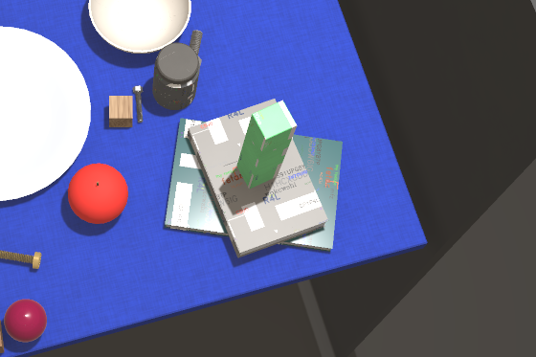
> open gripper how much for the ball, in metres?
0.05
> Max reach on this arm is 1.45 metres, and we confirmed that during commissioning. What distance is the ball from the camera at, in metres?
1.65
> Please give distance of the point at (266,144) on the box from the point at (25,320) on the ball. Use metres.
0.39
